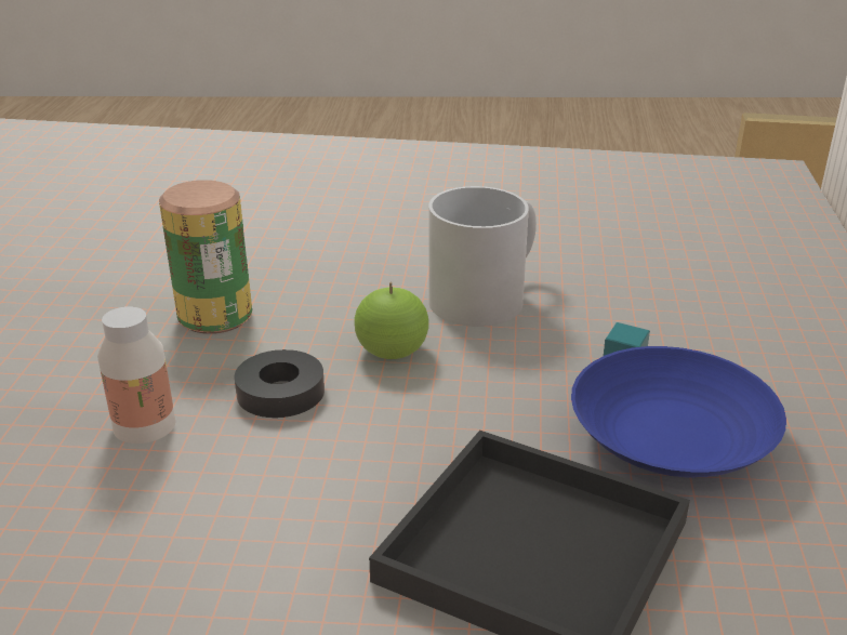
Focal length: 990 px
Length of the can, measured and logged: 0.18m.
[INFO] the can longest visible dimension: 0.18m
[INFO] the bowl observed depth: 1.1m
